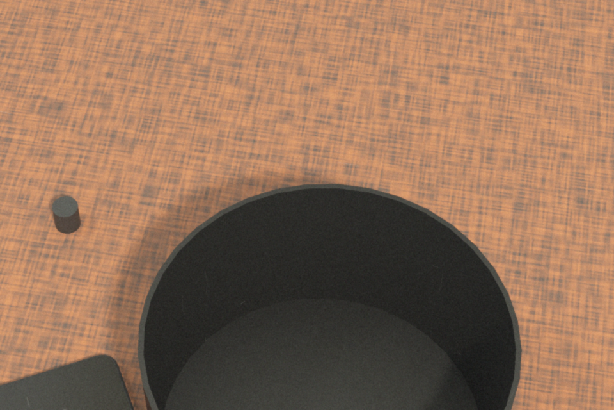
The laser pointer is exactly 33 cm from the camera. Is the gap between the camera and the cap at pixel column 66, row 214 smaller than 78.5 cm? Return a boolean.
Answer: false
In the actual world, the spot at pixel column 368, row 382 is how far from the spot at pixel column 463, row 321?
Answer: Estimated: 7.2 cm.
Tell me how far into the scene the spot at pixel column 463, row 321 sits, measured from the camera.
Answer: That's 87.1 cm.
